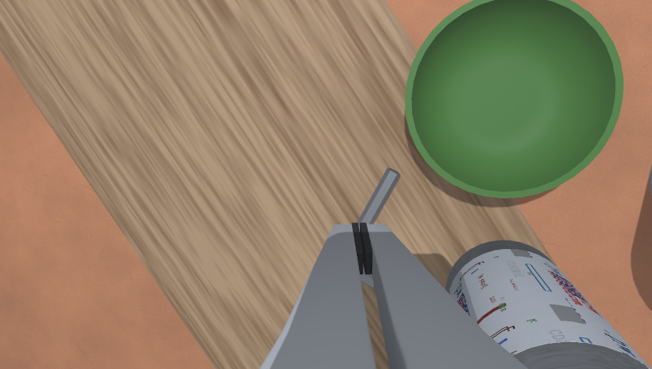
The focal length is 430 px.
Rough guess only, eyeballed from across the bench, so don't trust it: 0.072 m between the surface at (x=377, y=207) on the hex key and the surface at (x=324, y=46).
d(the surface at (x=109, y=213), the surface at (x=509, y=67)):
0.243 m.
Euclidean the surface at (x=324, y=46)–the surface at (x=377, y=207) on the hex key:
0.089 m.
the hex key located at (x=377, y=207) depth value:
0.225 m.
